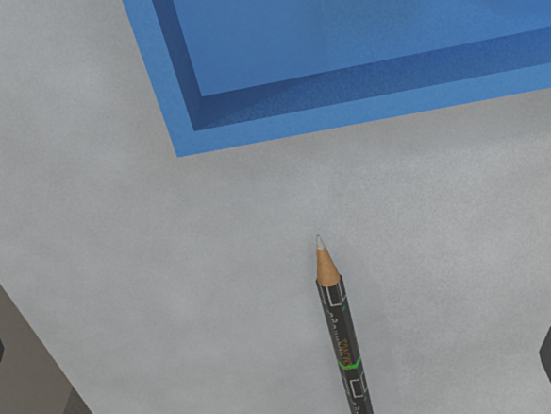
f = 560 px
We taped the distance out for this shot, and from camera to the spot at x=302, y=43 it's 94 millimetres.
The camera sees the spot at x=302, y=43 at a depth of 94 millimetres.
